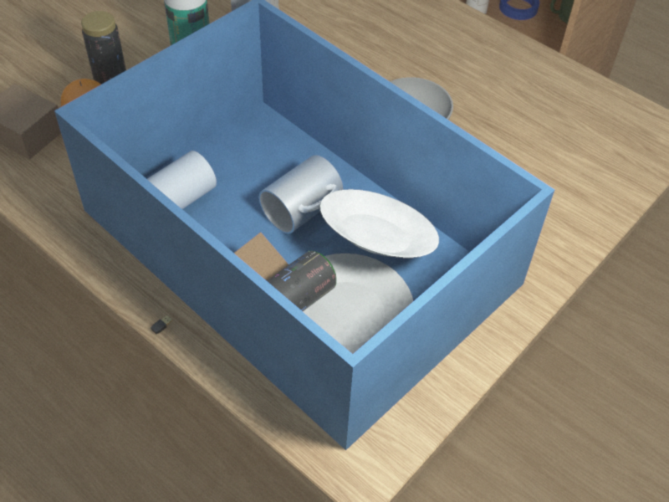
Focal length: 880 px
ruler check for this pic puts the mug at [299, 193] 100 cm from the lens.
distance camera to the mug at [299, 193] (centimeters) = 100
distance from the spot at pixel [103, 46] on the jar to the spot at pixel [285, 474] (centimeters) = 74.7
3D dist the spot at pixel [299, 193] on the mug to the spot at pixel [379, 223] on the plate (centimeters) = 9.7
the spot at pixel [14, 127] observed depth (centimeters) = 107.2
